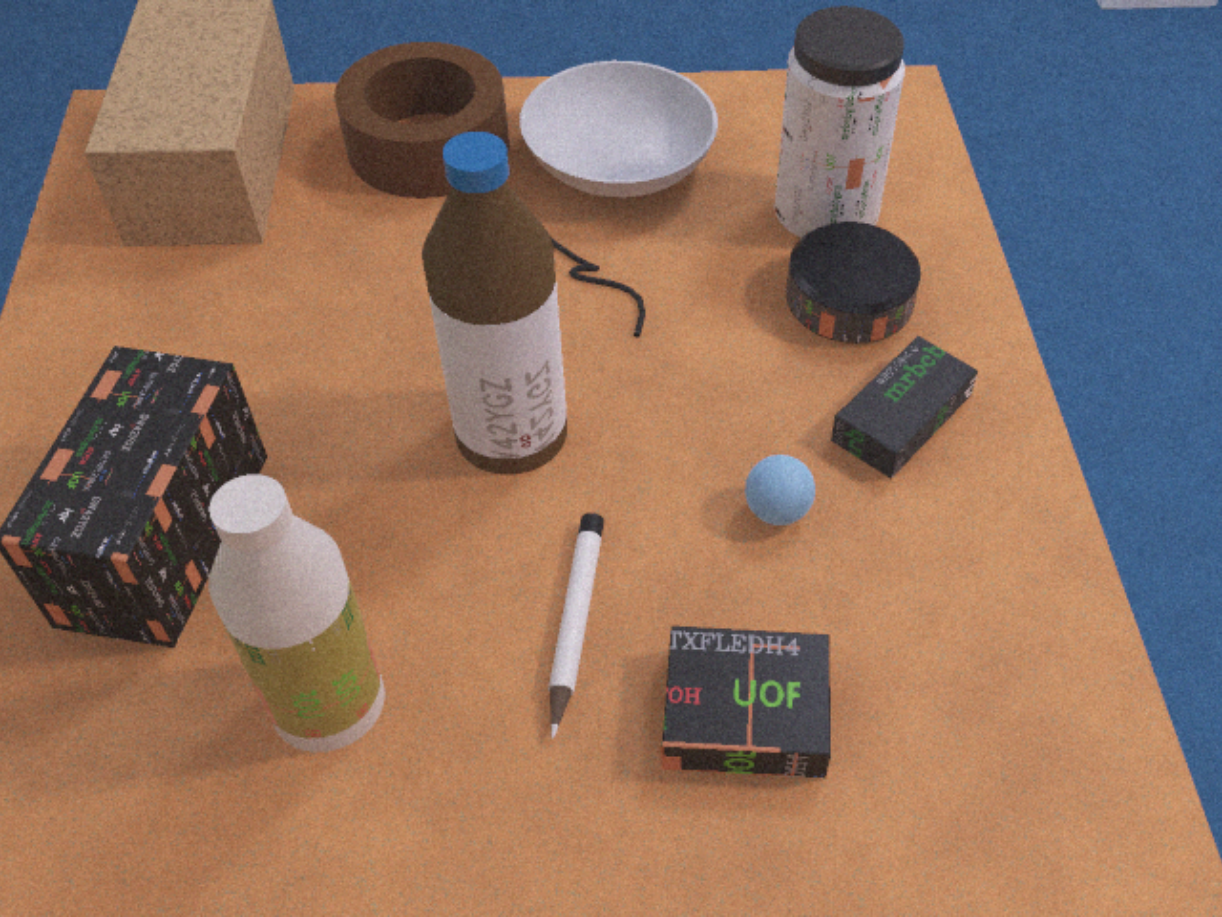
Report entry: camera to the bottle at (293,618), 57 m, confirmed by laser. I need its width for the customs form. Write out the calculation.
57 m can't be right, so I'll go by the picture.
Distance ≈ 56.8 cm
Edge pixels: (230, 637), (349, 586)
Span in pixels = √((349 − 230)² + (637 − 586)²) = 129 px
Focal length ≈ 1300 px
Actual span = distance × span in pixels ÷ focal length = 56.8 × 129 ÷ 1300 = 5.6 cm
